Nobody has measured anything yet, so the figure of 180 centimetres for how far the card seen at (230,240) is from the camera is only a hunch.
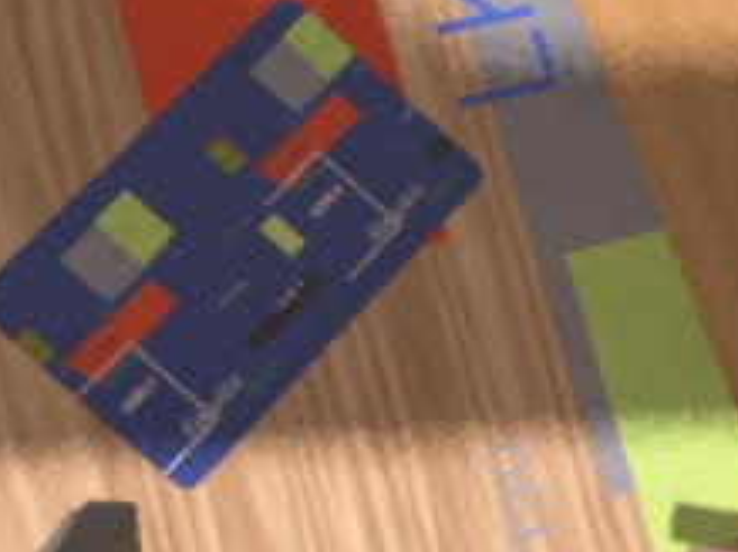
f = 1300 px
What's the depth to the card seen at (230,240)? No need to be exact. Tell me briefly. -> The camera is 26 centimetres from the card seen at (230,240).
